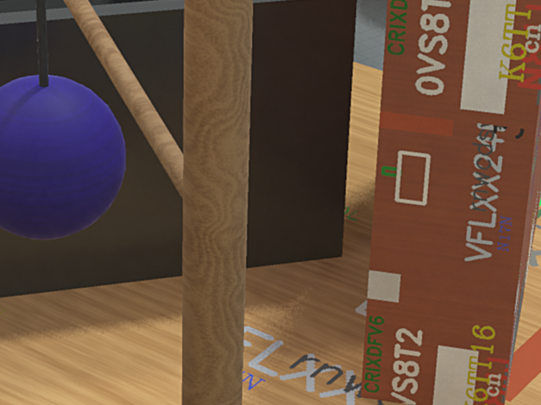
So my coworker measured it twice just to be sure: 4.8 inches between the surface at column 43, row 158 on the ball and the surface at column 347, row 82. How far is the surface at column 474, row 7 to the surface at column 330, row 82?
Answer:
Around 3.9 inches
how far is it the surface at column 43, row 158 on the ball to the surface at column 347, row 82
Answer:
4.8 inches
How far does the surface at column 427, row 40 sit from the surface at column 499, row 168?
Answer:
Around 1.5 inches
